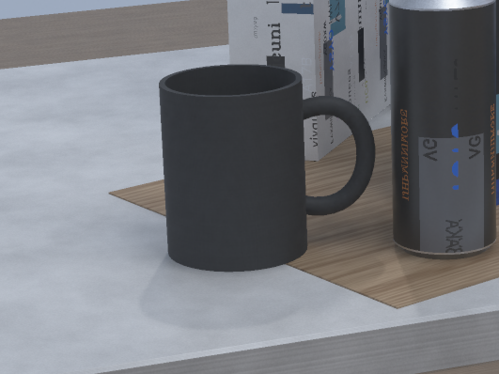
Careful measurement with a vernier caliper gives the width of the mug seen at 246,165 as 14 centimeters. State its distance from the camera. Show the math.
Physical span ~ 14.0 cm (your figure)
Opposite edges: (163, 171), (374, 160)
Apparent span = sqrt((374 - 163)**2 + (171 - 160)**2) = 211 px
Focal length ~ 1750 px
Distance from the camera = focal length * physical span / apparent span = 1750 * 14.0 / 211 = 116.1 cm
